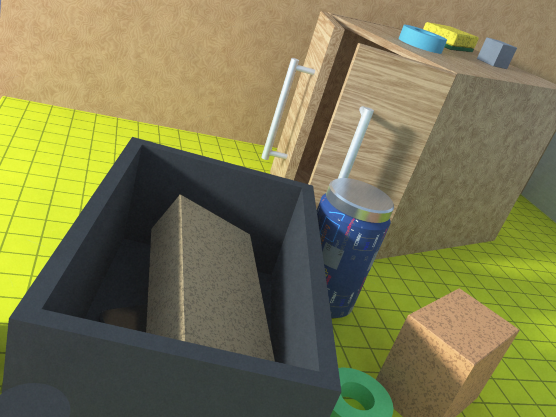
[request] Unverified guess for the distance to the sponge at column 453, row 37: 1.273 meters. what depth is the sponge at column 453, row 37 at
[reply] 0.829 meters.
